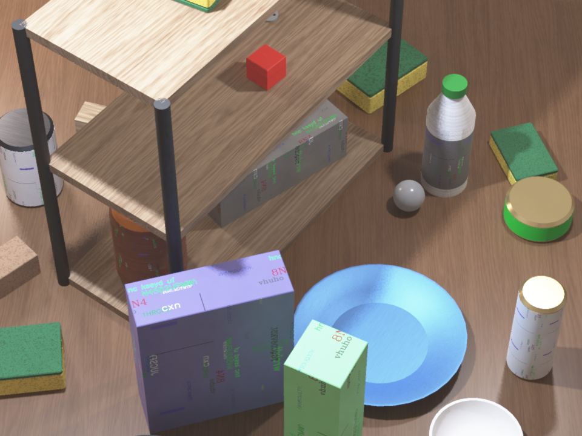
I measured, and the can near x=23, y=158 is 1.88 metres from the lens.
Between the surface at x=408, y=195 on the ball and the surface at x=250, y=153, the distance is 0.28 metres.
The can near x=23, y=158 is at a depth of 1.88 metres.
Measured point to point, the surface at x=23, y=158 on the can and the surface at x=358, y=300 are 0.44 metres apart.
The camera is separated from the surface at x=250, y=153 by 1.72 metres.
